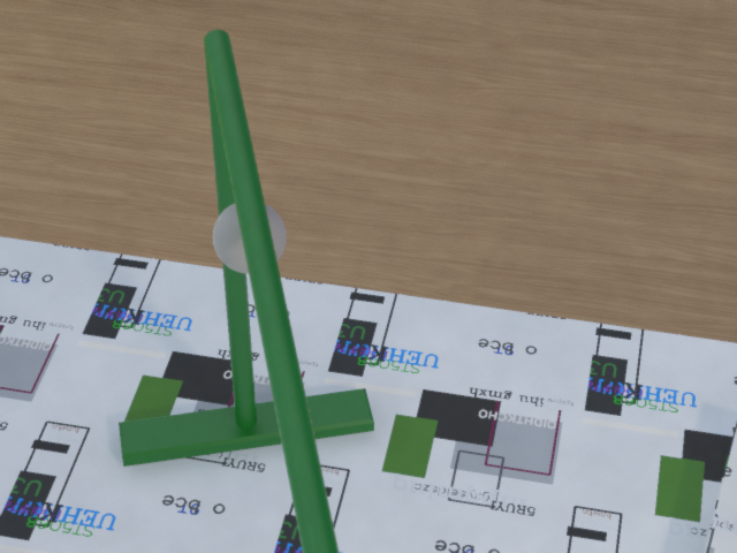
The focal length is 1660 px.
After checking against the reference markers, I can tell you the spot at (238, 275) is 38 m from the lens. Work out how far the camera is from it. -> 38 m can't be right. It looks like about 38 inches.
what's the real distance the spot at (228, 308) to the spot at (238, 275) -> They're about 1 inch apart.
